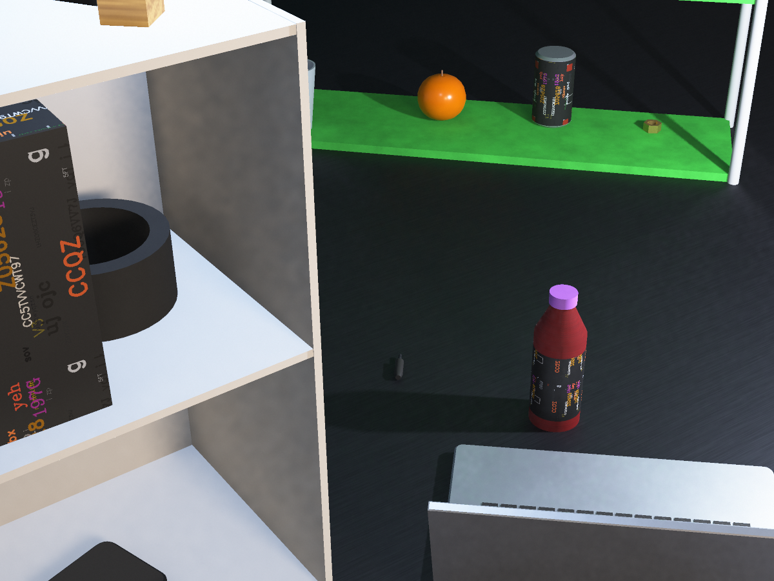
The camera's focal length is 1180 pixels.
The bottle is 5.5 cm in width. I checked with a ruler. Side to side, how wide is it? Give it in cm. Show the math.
Real size: about 5.5 cm, as given
So the width is 5.5 cm.
